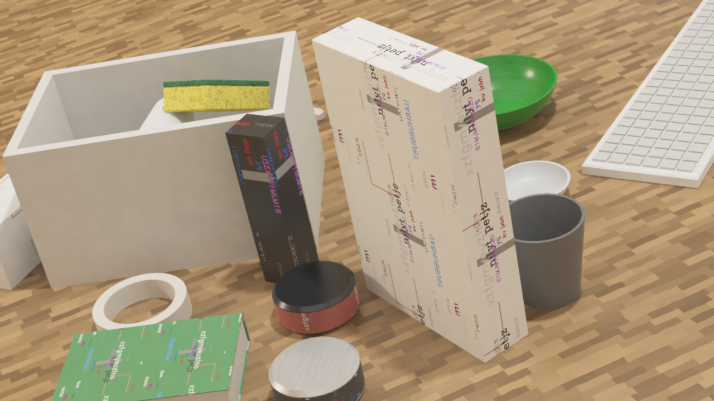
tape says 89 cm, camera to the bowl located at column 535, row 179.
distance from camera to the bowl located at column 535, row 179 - 89 cm
